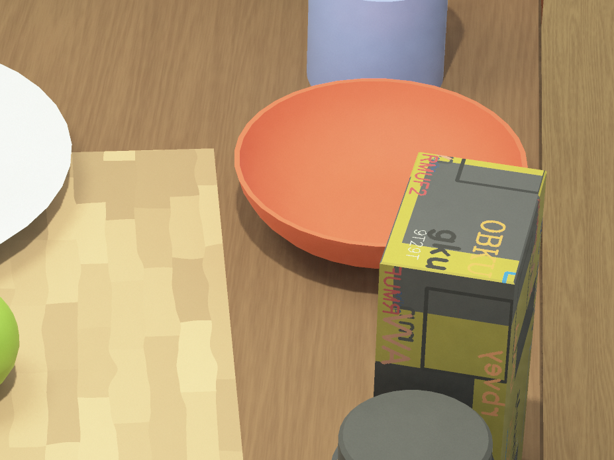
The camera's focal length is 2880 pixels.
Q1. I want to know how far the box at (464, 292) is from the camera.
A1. 1.31 metres

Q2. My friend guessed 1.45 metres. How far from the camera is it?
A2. 1.31 metres

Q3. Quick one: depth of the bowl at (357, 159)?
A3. 1.68 metres

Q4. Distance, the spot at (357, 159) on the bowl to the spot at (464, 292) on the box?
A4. 0.38 metres

